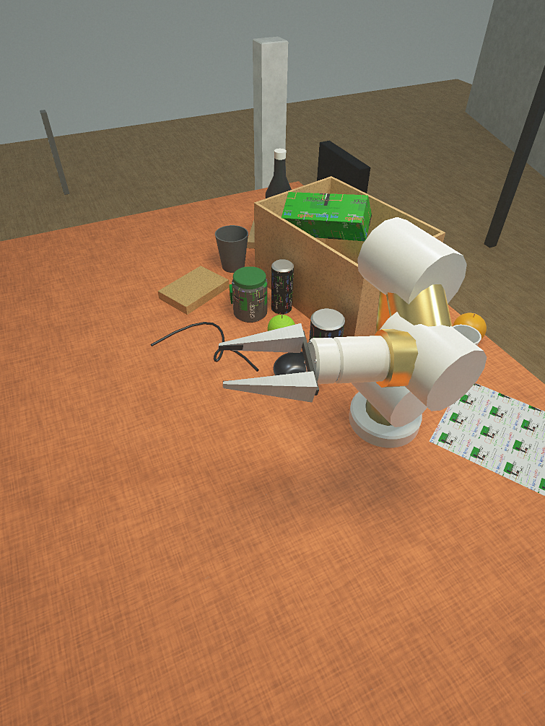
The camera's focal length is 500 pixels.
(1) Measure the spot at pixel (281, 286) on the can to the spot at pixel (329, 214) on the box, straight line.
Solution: 20 centimeters
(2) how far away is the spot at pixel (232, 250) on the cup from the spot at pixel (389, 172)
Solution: 332 centimeters
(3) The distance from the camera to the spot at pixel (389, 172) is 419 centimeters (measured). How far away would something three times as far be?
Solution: 1257 centimeters
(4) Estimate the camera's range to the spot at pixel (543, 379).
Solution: 244 centimeters
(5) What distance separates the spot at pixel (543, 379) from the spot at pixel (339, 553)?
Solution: 204 centimeters
